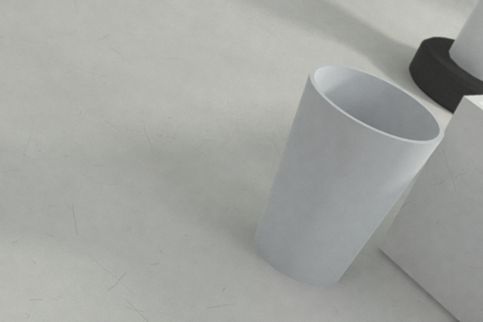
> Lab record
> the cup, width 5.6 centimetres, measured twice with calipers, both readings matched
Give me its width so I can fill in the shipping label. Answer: 5.6 centimetres
